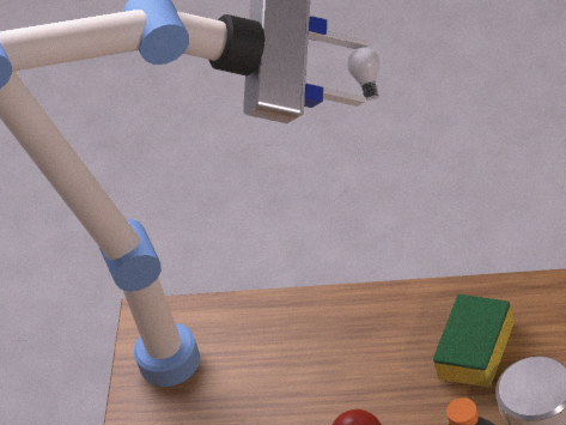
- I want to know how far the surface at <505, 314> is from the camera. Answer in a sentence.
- The surface at <505, 314> has a depth from the camera of 3.35 metres.
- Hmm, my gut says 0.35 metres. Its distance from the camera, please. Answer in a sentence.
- Seen from the camera, the surface at <505, 314> lies at a depth of 3.35 metres.
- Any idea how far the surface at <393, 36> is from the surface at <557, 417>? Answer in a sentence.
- The direct distance between the surface at <393, 36> and the surface at <557, 417> works out to 1.74 metres.
